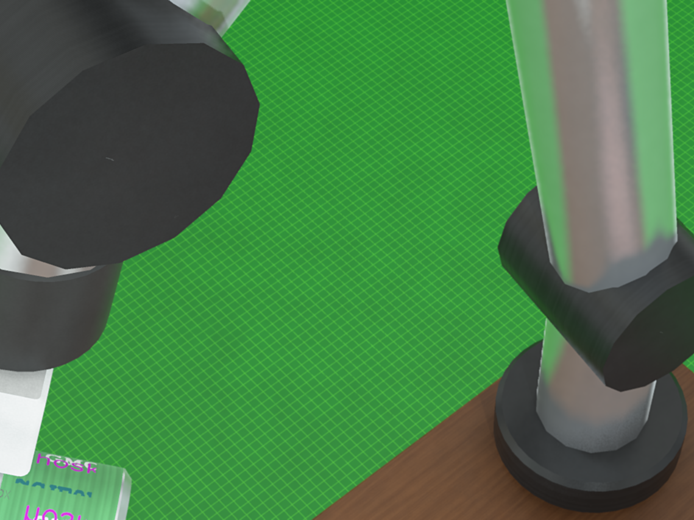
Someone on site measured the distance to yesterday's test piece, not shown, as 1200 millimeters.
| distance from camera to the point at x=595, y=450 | 1041 millimeters |
